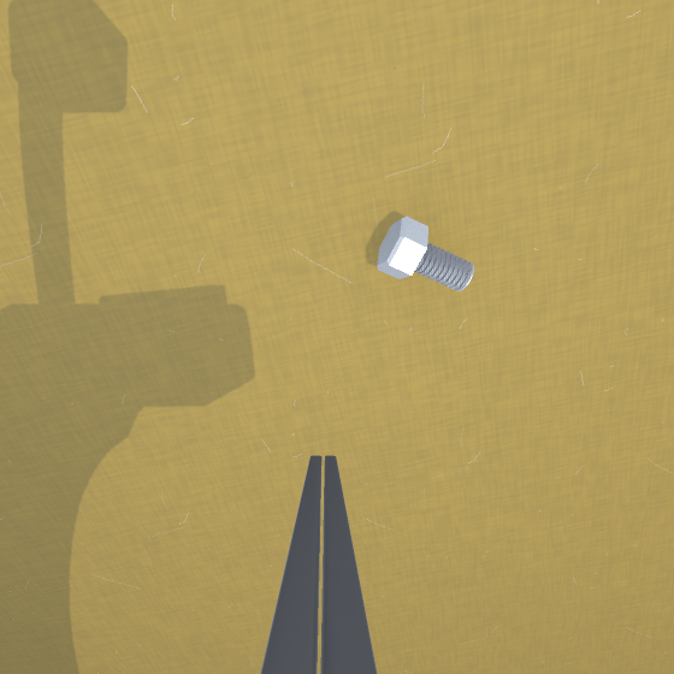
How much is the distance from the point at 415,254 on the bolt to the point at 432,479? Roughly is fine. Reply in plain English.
A straight line from the point at 415,254 on the bolt to the point at 432,479 would be 17 centimetres long.
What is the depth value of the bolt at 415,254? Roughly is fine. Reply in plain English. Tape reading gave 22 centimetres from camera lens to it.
The distance between the lens and the bolt at 415,254 is 22 centimetres.
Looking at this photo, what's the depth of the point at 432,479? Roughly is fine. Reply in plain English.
The camera is separated from the point at 432,479 by 32 centimetres.
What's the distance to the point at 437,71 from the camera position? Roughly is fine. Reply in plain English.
The camera sees the point at 437,71 at a depth of 21 centimetres.
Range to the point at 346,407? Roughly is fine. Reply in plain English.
The camera sees the point at 346,407 at a depth of 29 centimetres.
